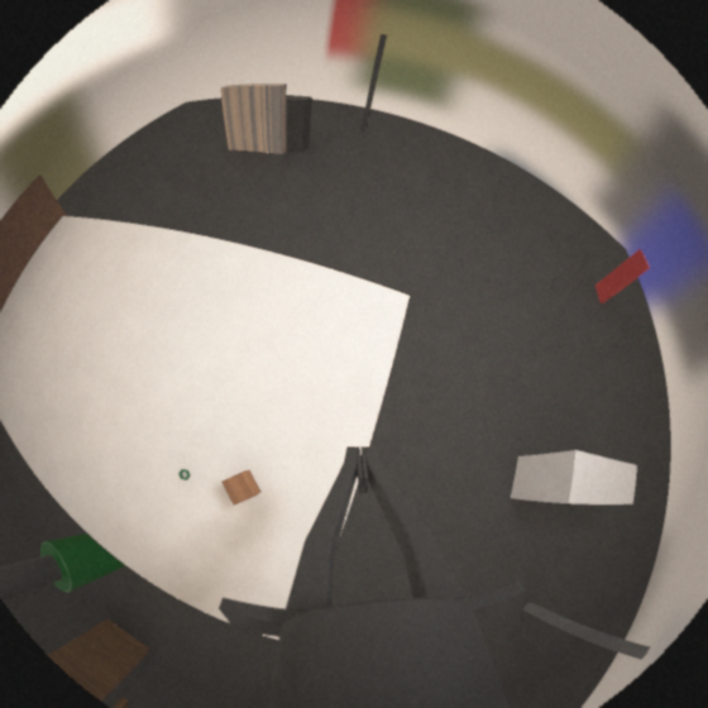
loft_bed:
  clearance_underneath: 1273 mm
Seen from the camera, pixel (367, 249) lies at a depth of 1620 mm.
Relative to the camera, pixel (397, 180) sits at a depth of 2005 mm.
